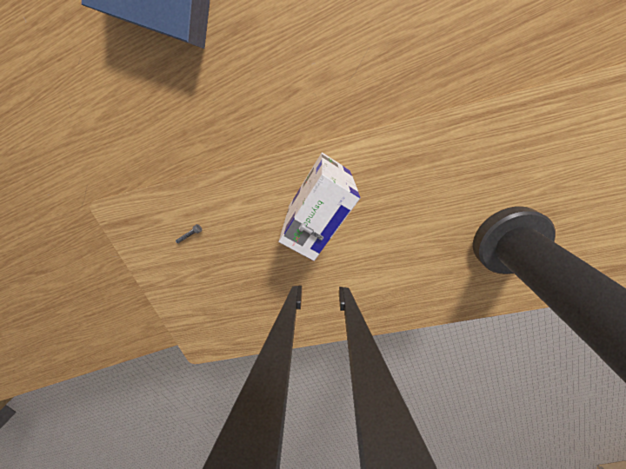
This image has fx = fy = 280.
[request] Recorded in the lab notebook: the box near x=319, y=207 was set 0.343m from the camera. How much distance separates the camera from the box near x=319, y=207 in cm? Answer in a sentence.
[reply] The camera is 34.3 centimeters from the box near x=319, y=207.
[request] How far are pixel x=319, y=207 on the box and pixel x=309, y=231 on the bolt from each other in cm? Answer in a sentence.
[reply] It comes to 3.3 centimeters.
